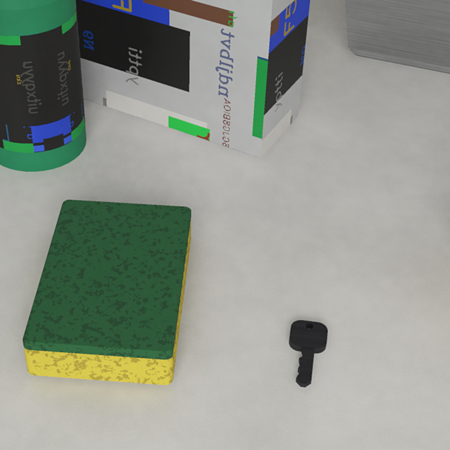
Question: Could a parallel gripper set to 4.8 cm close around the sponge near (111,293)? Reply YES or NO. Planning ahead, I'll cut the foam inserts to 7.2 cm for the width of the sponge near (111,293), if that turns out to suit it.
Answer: NO.

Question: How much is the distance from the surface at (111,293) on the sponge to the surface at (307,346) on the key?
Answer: 10.6 cm.

